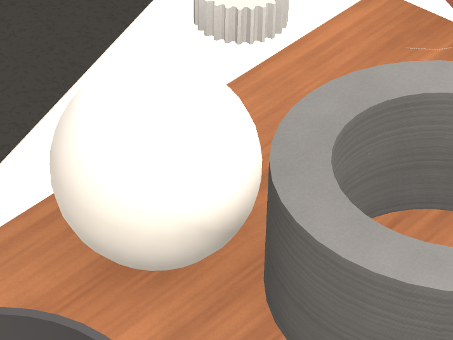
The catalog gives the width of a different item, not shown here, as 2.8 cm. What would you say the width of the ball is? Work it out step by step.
Depth ≈ 45.2 cm
Edges: (80, 239), (230, 89)
Size in pixels = √((230 - 80)² + (239 - 89)²) = 212 px
Focal length ≈ 1480 px
Actual size = depth · size in pixels / focal length = 45.2 · 212 / 1480 = 6.5 cm
